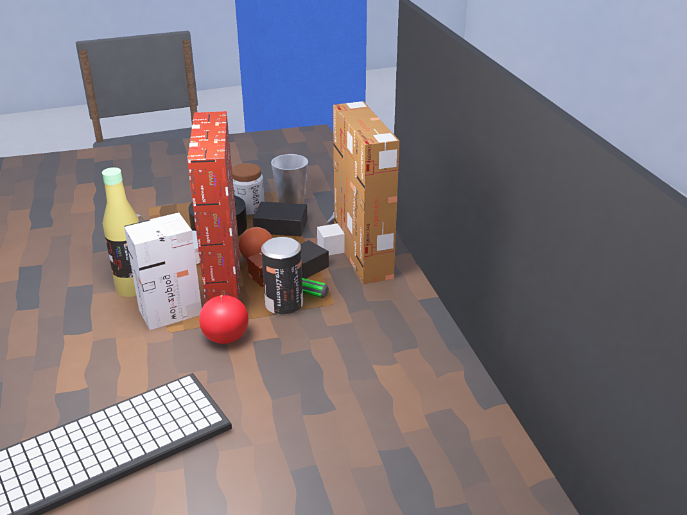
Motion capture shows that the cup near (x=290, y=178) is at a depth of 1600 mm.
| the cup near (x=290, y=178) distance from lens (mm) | 1600 |
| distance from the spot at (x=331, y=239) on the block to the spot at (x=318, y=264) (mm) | 73 |
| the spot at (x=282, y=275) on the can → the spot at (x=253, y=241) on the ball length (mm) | 179 |
